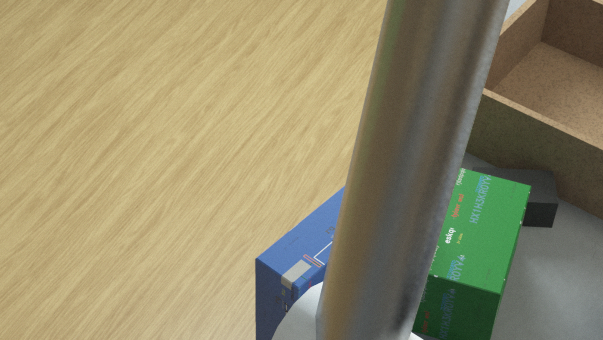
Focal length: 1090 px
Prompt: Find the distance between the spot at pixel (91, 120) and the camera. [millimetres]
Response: 2064

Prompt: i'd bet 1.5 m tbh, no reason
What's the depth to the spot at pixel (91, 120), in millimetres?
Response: 2064

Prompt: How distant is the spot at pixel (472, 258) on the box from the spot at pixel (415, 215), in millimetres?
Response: 307

